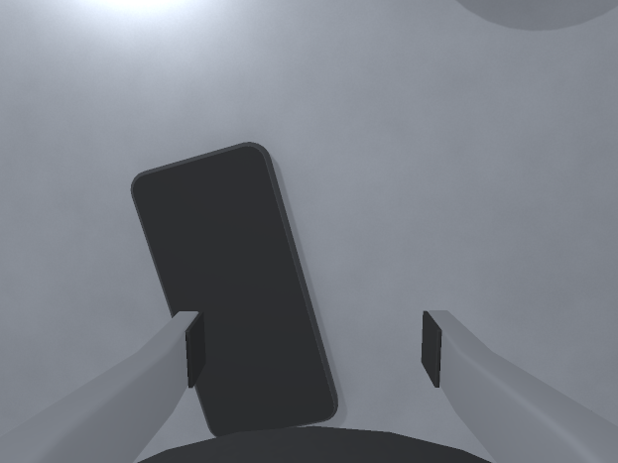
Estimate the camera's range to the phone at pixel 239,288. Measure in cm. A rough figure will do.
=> 22 cm
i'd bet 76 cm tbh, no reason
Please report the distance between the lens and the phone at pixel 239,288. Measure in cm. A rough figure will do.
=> 22 cm
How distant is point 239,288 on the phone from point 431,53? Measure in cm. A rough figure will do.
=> 14 cm
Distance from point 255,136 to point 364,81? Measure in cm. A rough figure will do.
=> 6 cm
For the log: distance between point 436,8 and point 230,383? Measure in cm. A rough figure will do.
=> 21 cm
